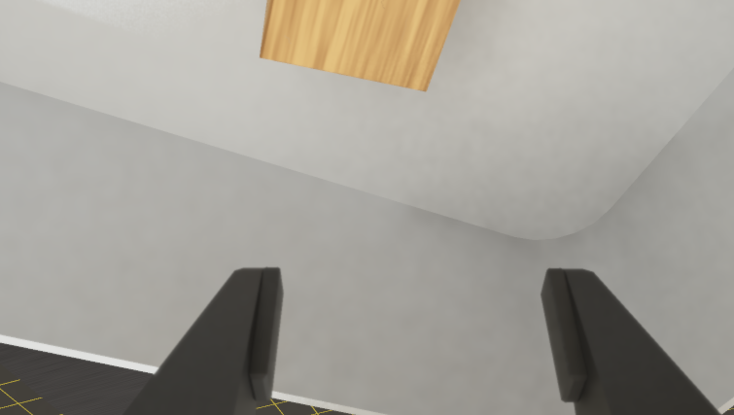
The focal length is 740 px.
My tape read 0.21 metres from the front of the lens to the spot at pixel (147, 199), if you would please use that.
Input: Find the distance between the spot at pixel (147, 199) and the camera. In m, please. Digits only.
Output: 0.21
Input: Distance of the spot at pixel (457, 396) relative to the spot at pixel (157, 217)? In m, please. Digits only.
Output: 0.097
